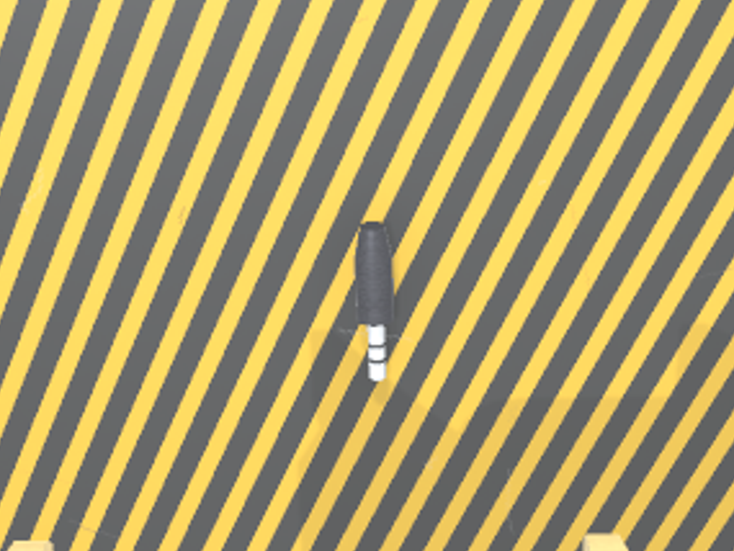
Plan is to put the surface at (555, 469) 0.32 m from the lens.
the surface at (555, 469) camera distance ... 0.285 m
